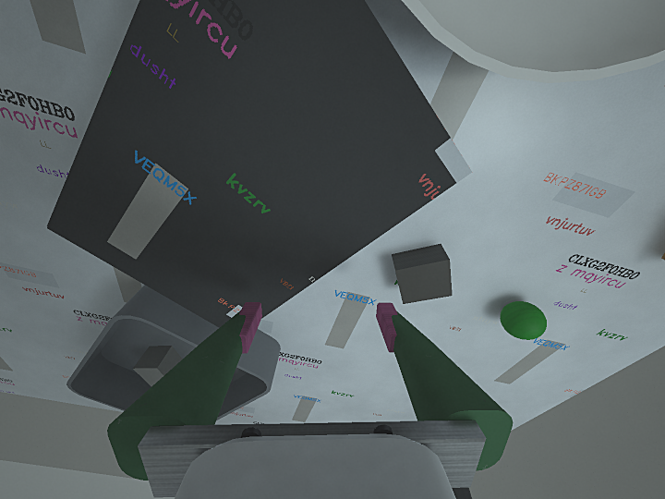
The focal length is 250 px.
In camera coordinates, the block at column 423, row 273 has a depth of 0.163 meters.
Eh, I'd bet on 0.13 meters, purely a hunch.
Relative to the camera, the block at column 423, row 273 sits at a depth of 0.163 meters.
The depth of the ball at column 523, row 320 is 0.177 meters.
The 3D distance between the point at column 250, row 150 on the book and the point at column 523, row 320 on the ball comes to 0.209 meters.
